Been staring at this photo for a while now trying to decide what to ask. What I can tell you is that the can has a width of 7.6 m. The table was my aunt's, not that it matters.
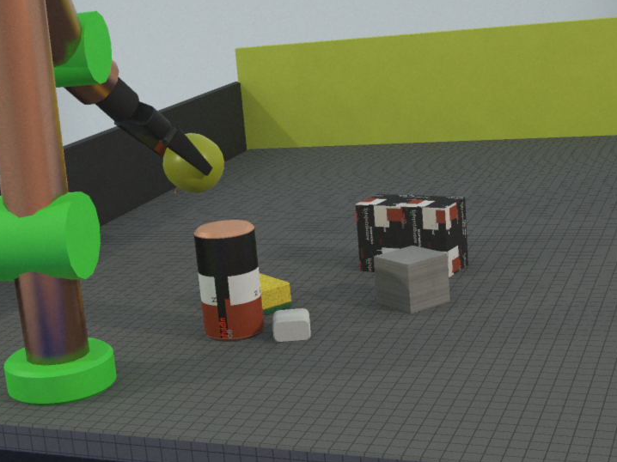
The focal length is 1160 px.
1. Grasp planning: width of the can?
7.6 m can't be right. It looks like about 0.06 m.
